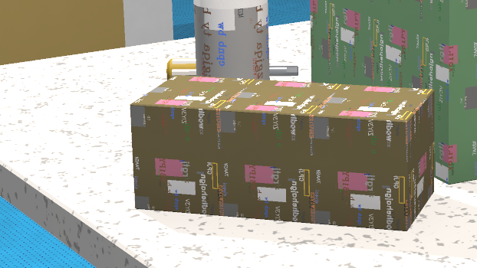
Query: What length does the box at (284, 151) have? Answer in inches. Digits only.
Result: 7.8
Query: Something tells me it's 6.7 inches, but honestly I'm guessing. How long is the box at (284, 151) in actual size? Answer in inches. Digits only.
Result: 7.8
